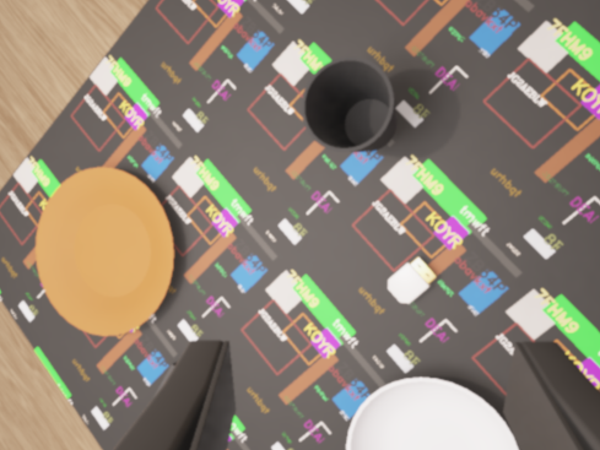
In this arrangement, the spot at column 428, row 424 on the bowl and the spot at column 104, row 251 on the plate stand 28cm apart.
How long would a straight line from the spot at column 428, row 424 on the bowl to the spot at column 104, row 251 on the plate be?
28cm
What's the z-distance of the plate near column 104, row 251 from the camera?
41.1cm
